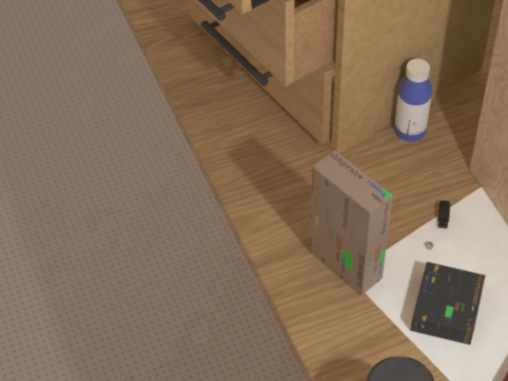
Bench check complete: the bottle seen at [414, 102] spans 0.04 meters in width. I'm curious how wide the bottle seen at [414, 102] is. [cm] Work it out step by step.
Physical size = 4.0 cm (as stated)
Answer: 4.0 cm
